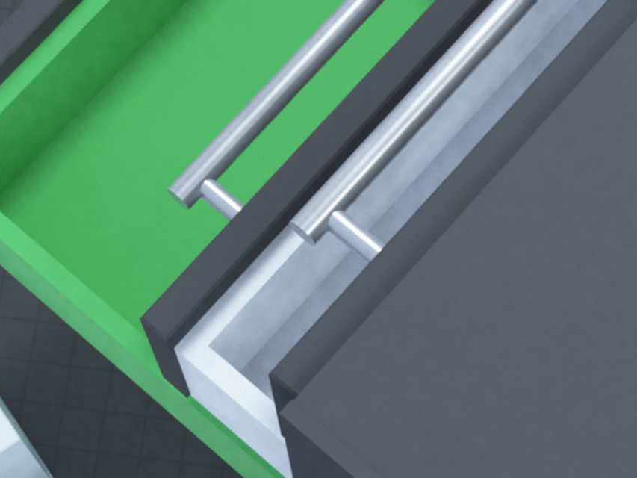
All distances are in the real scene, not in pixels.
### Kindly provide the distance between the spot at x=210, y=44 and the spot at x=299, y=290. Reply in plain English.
Estimated: 0.182 metres.

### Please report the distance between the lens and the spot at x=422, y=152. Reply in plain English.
0.815 metres from the camera.

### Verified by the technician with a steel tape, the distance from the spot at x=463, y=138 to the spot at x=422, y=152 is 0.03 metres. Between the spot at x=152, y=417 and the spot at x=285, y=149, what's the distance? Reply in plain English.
It comes to 0.217 metres.

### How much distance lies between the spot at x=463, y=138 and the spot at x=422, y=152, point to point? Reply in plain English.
I get 0.03 metres.

